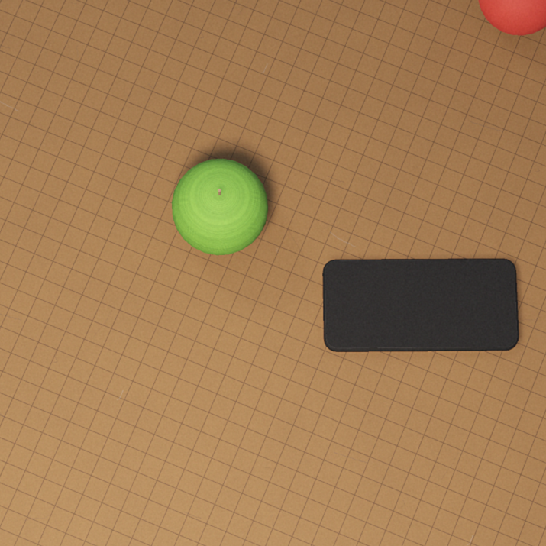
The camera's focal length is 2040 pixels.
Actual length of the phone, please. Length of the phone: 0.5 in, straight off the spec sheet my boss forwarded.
That 0.5 in doesn't fit this picture. I'd estimate 0.5 feet.

